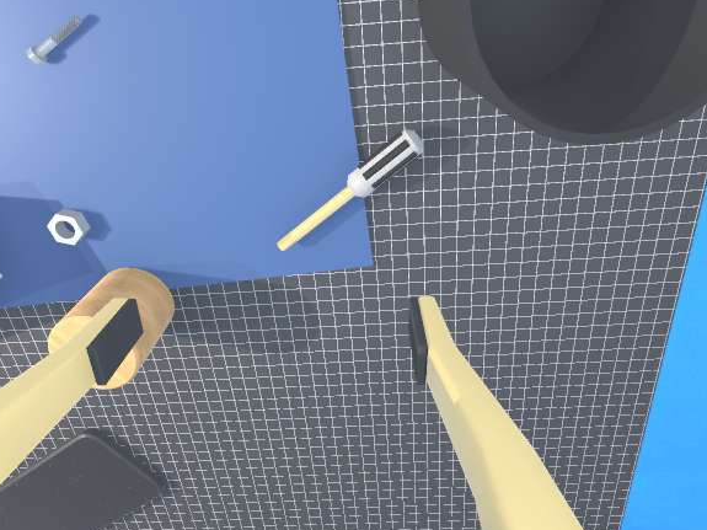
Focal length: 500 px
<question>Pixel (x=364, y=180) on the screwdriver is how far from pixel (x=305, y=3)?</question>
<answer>8.1 cm.</answer>
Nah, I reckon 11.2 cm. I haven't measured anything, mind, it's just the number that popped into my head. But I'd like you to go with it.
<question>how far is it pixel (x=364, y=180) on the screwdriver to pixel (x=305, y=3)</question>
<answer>8.1 cm.</answer>
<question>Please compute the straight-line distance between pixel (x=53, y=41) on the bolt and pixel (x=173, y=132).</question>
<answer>6.2 cm.</answer>
